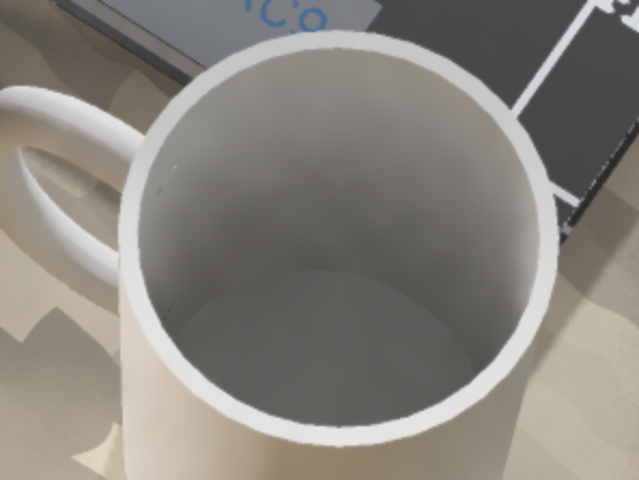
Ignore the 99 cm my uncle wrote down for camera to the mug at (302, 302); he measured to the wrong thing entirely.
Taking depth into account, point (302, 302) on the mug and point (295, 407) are 2 cm apart.
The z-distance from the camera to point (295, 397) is 80 cm.
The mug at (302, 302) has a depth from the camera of 80 cm.
